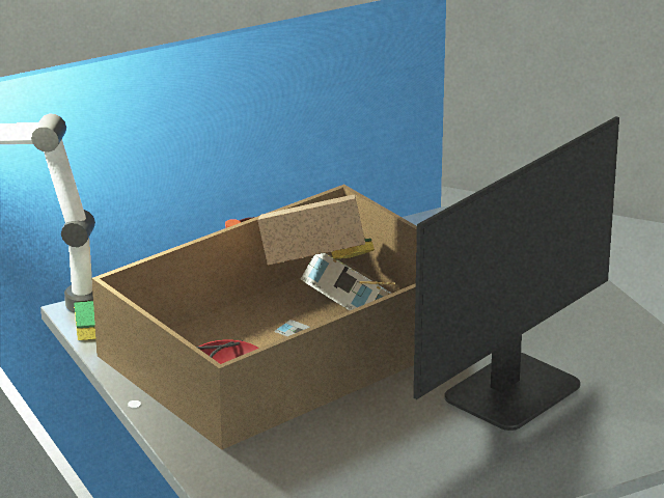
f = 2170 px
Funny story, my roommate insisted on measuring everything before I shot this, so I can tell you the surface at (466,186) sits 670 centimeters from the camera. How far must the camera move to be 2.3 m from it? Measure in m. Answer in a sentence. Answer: It works out to 4.4 m.
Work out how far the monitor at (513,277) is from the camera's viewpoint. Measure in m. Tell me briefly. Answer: 3.84 m.
